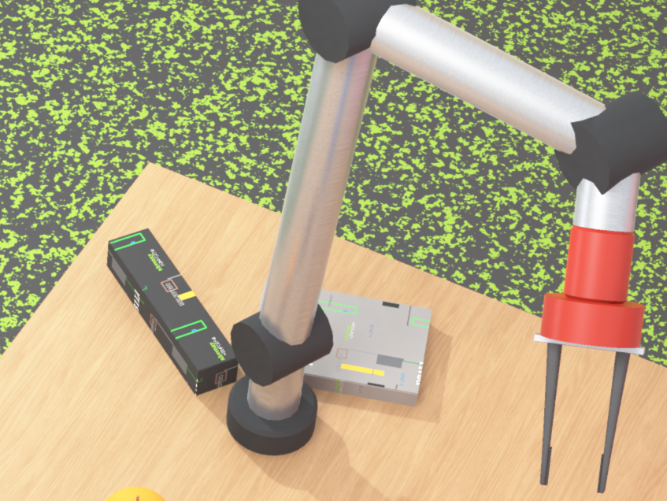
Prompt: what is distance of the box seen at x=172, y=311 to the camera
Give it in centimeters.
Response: Roughly 265 centimetres.

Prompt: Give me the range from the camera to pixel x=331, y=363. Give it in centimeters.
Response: It's 265 centimetres away.

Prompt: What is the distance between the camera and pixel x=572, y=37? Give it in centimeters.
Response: About 415 centimetres.

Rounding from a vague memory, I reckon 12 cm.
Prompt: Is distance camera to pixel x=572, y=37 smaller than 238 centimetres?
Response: no

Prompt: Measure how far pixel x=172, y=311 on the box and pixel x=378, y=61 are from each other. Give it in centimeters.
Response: About 146 centimetres.

